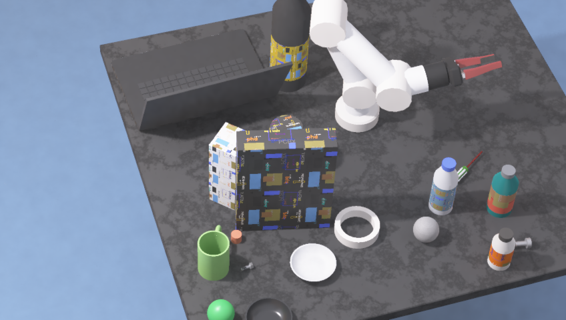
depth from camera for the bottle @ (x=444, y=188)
It's about 3.13m away.
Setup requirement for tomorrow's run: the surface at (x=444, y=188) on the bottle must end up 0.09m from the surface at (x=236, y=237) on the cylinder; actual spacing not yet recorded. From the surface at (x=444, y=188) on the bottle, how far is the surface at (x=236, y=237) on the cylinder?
Around 0.46m, point to point.
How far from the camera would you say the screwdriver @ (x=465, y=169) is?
Estimated at 3.27m.
